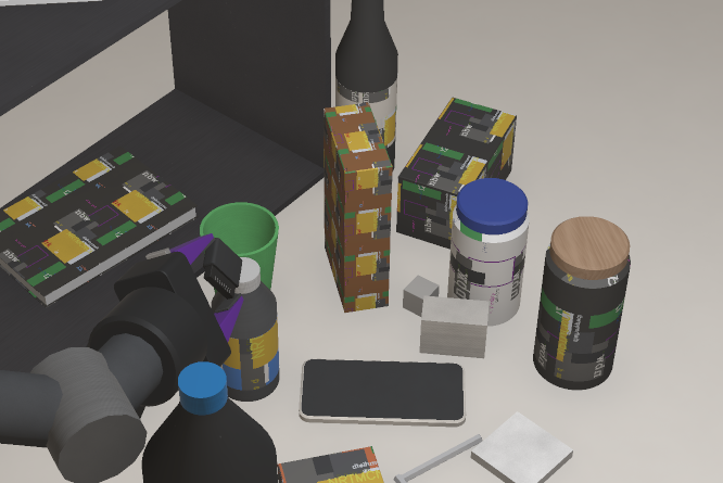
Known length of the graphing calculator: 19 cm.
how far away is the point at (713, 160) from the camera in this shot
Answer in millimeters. Its depth is about 1608 millimeters.
